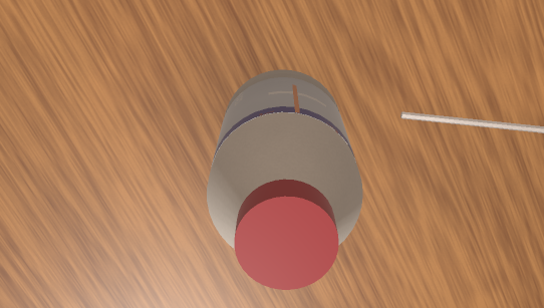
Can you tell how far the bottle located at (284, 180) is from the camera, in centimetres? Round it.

20

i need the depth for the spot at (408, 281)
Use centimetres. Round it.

32

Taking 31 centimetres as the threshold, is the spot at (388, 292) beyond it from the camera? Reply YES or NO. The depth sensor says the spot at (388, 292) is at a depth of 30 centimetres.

NO

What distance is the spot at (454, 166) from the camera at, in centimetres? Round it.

28

